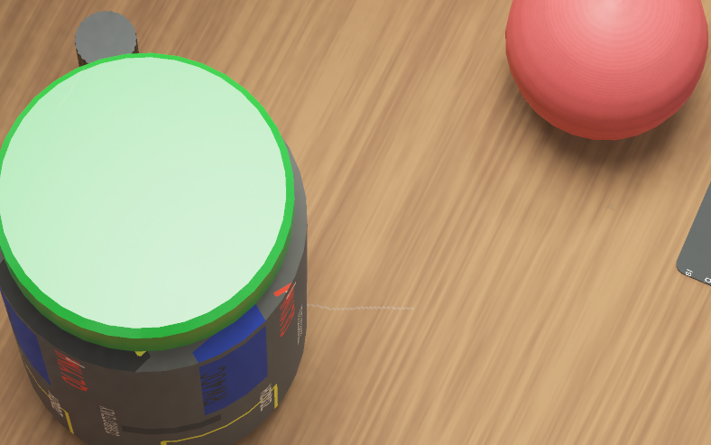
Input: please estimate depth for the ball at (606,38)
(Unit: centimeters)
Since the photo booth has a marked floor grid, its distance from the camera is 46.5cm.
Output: 46.5
